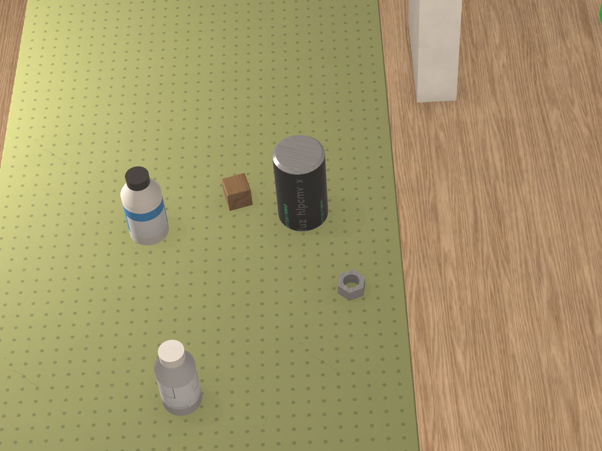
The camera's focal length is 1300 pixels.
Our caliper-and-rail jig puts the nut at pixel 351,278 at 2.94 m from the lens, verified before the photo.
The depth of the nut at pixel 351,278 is 2.94 m.
